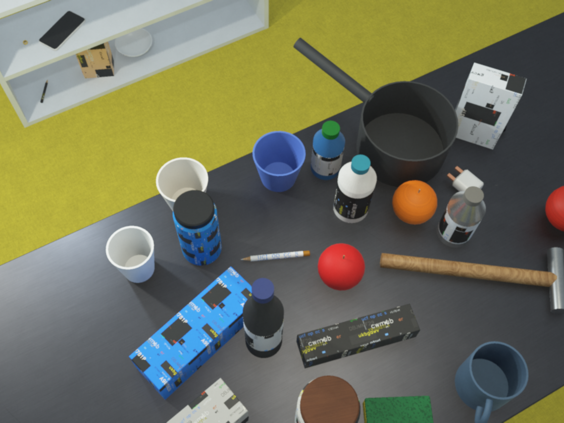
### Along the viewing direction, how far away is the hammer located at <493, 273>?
~45.3 in

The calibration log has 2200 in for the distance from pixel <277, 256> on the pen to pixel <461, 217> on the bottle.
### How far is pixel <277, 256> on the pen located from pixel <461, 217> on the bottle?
That 2200 in doesn't fit this picture. I'd estimate 12.3 in.

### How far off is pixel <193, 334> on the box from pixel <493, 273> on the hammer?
~19.9 in

